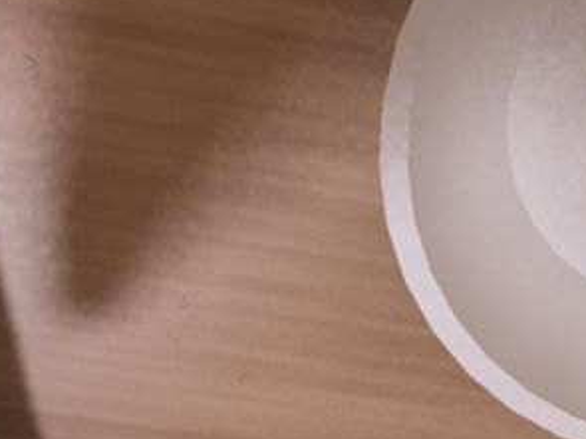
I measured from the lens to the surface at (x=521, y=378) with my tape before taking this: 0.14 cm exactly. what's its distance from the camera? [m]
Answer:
Roughly 0.14 m. The 0.14 cm figure must have the wrong number or unit.
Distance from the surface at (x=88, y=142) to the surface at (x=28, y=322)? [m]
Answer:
0.026 m
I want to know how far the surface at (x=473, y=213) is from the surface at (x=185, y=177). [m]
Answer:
0.035 m
